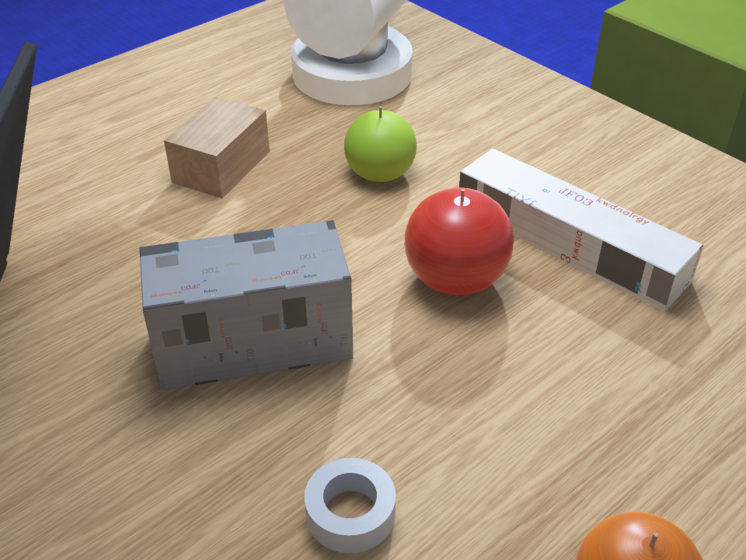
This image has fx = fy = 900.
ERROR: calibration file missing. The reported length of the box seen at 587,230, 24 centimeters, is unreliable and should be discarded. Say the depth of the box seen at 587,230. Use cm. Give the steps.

Actual span ≈ 20.0 cm
Endpoints: (464, 168), (691, 282)
Span in pixels = √((691 - 464)² + (282 - 168)²) = 254 px
Depth = focal length · actual span / span in pixels = 900 · 20.0 / 254 = 70.9 cm
